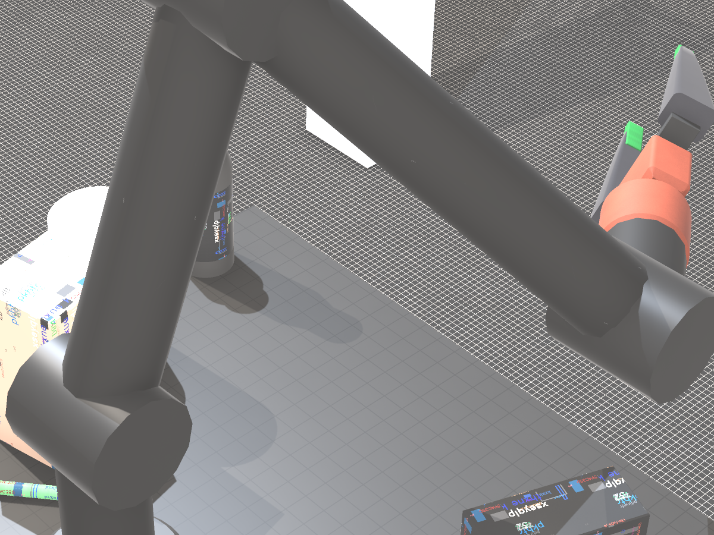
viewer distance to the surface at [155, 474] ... 966 mm.
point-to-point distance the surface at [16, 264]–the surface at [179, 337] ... 181 mm.
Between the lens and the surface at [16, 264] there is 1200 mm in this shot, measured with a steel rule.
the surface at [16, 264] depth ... 1200 mm.
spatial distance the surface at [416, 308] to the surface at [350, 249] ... 191 mm.
